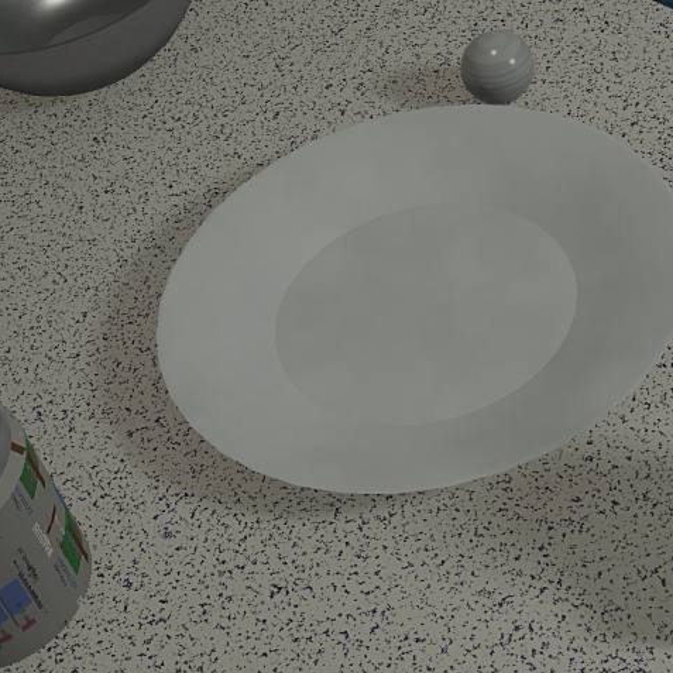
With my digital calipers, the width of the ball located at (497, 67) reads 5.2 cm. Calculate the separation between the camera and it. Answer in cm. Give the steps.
Physical size = 5.2 cm (given)
Edges: (471, 93), (523, 41)
Size in pixels = sqrt((523 - 471)^2 + (93 - 41)^2) = 74 px
Focal length ≈ 1570 px
Distance from the camera = focal length * physical size / size in pixels = 1570 * 5.2 / 74 = 110.3 cm
